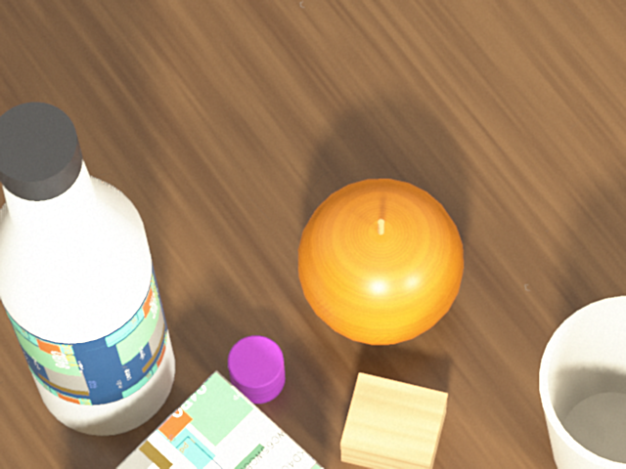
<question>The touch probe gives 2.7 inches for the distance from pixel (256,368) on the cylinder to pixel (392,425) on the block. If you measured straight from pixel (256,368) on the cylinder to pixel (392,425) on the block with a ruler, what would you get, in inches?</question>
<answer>It's 2.7 inches.</answer>
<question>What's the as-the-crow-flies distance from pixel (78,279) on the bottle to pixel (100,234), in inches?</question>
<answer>I get 0.8 inches.</answer>
